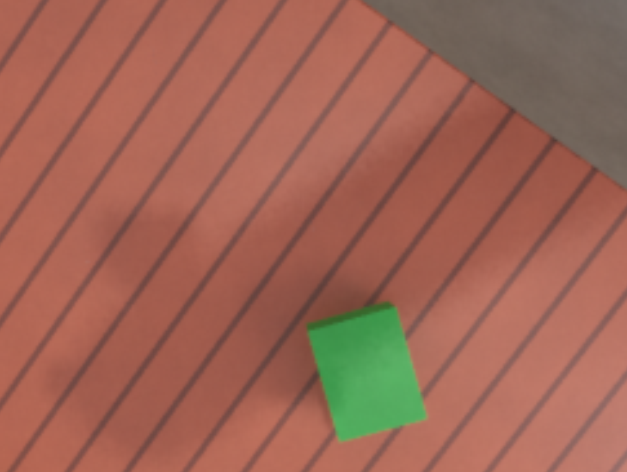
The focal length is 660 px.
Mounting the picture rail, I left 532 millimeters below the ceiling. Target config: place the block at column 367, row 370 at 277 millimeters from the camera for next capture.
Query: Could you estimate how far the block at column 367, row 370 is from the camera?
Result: Its depth is about 315 millimeters.
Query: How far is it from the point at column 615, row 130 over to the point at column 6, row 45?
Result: Just about 442 millimeters.
